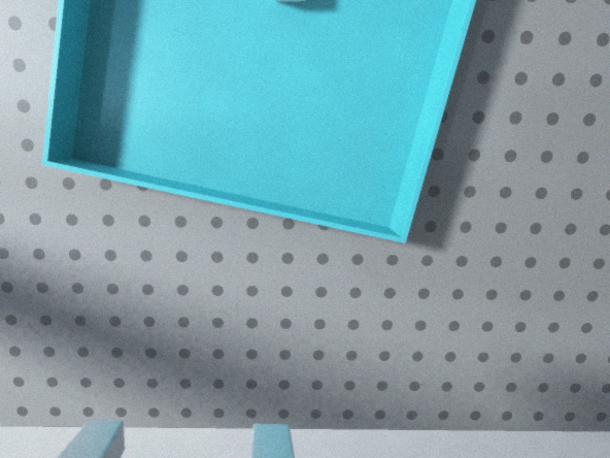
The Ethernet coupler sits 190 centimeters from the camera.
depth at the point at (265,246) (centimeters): 29.9
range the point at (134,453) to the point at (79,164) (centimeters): 121.1
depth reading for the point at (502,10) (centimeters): 27.7
